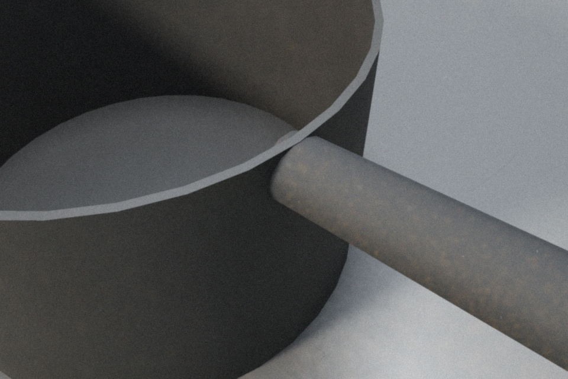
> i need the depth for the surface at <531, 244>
Roughly 120 mm.
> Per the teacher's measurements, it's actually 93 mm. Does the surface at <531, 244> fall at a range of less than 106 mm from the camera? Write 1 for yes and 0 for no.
1
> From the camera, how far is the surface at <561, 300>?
Roughly 86 mm.
